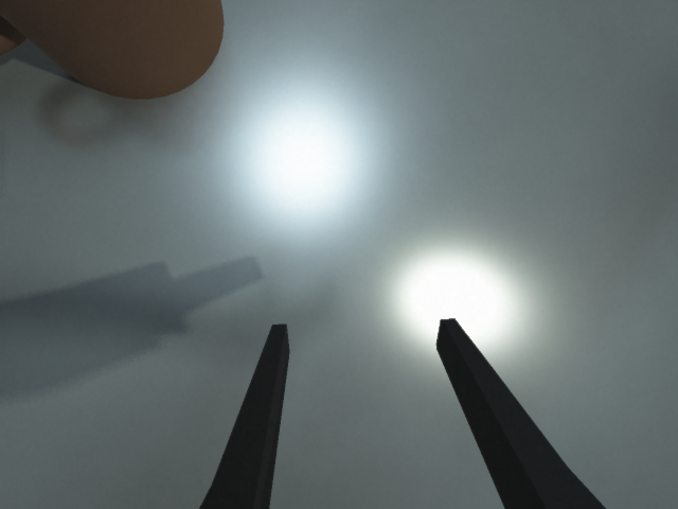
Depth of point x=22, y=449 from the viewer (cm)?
15.2
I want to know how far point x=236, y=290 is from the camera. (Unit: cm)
17.1
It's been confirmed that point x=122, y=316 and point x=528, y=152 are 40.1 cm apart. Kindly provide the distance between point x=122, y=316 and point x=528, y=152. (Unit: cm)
40.1
